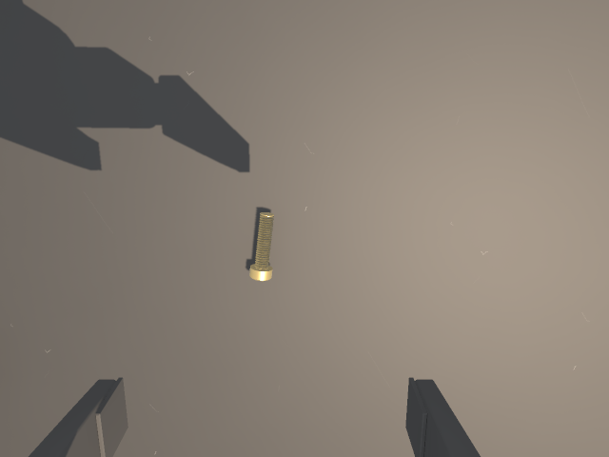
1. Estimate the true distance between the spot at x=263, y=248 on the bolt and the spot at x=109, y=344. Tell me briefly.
That's roughly 6 inches.
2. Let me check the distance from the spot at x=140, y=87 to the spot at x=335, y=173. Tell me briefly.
Roughly 5 inches.
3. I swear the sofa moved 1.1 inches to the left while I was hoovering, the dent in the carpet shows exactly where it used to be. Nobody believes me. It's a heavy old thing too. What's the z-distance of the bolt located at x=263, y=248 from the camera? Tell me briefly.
About 13 inches from the camera.
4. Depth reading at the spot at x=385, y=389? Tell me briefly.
14 inches or so.
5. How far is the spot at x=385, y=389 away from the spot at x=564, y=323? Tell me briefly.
Close to 5 inches.
